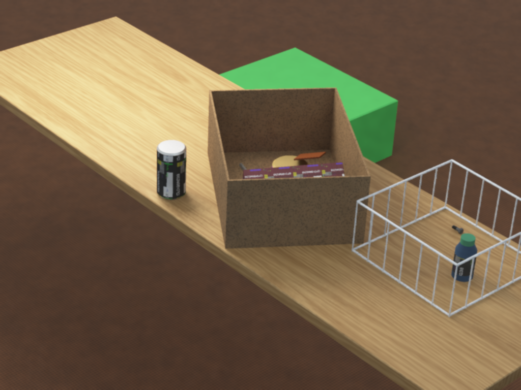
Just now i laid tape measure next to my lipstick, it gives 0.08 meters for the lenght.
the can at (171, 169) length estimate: 0.13 meters
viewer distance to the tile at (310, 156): 2.92 meters
